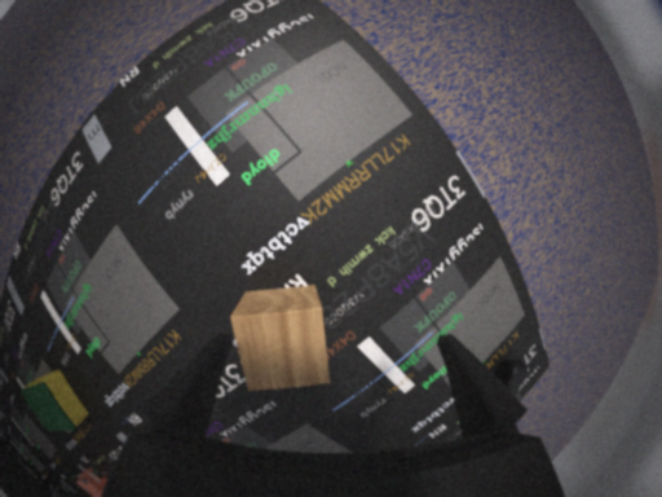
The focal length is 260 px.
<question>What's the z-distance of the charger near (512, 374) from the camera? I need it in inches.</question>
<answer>7.3 inches</answer>
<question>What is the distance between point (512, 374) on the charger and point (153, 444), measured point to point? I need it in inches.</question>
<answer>10.8 inches</answer>
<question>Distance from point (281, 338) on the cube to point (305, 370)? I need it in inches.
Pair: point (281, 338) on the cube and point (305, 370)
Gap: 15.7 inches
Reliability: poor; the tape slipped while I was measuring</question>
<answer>0.9 inches</answer>
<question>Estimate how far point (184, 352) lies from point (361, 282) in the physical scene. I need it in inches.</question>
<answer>5.6 inches</answer>
